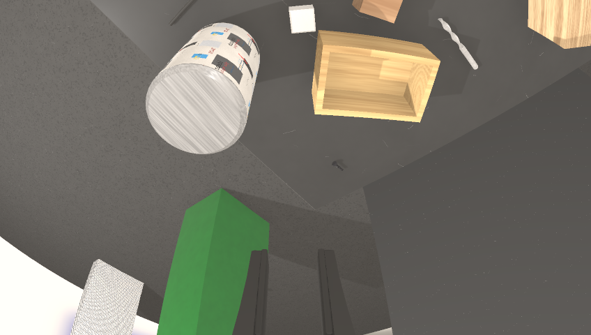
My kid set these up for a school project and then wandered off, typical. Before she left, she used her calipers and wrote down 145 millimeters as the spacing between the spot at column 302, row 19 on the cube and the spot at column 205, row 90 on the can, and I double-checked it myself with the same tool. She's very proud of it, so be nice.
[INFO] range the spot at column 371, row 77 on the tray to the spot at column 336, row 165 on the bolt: 159 millimeters
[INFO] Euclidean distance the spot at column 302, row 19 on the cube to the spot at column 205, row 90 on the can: 145 millimeters
